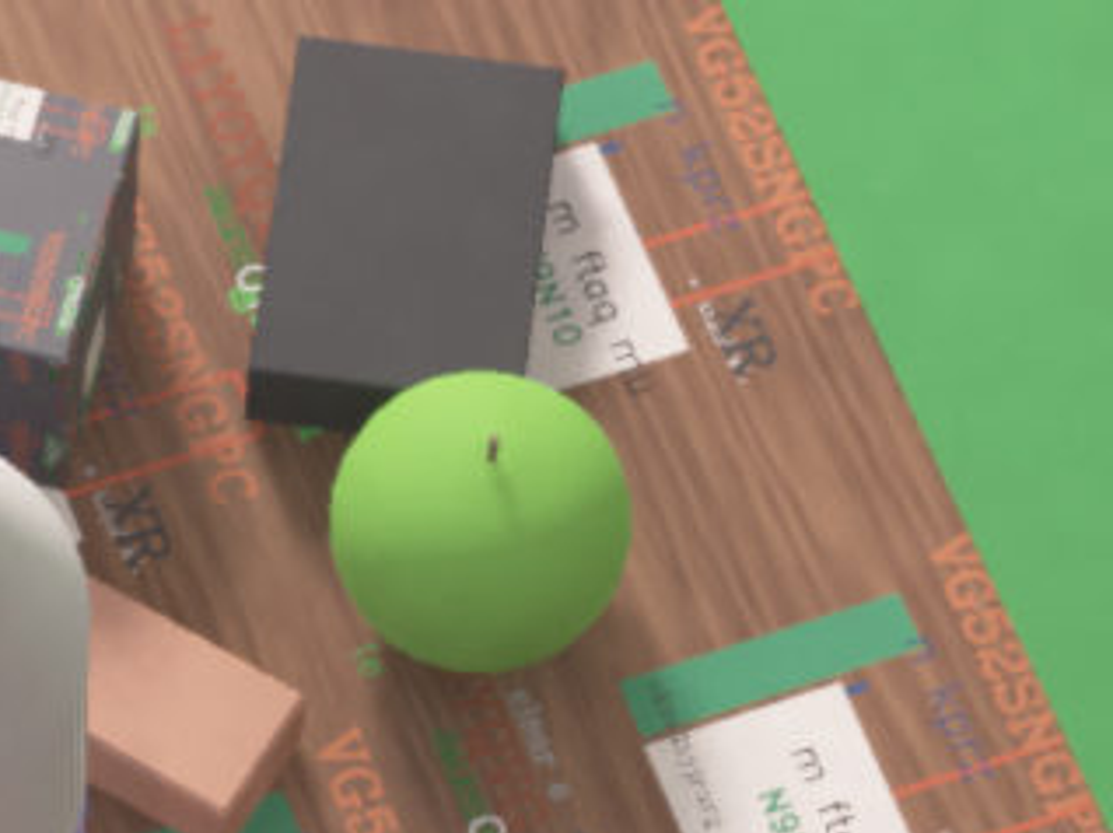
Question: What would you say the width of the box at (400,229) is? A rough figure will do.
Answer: 7 centimetres

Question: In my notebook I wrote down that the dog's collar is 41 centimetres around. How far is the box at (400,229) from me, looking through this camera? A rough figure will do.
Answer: 142 centimetres

